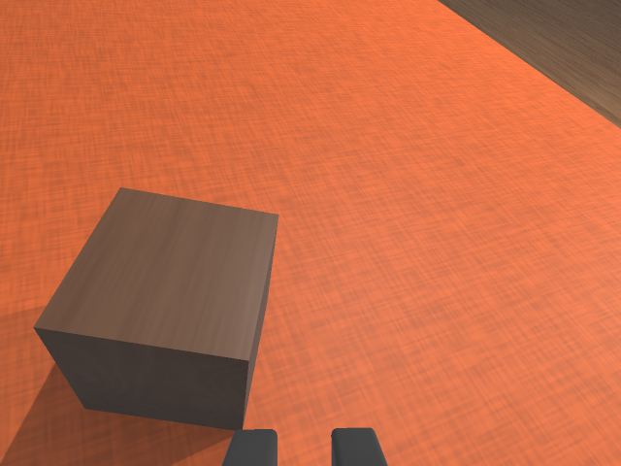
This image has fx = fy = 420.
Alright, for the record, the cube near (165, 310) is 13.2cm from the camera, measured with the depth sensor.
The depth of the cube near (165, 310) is 13.2cm.
